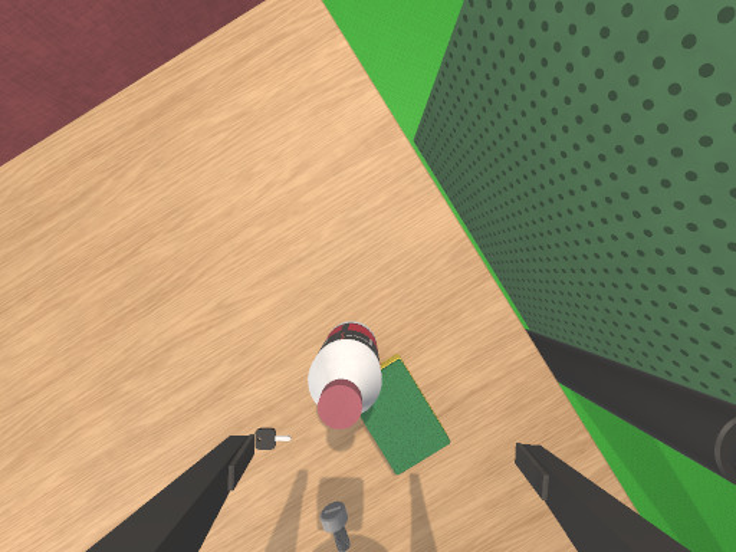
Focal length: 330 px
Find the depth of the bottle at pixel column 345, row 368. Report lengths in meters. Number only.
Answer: 0.248
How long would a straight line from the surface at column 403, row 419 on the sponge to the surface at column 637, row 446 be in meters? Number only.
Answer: 1.568
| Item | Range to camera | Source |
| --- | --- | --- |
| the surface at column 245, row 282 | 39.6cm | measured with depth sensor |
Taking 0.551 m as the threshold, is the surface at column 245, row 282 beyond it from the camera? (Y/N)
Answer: N
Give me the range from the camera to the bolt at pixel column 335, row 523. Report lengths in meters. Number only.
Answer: 0.371
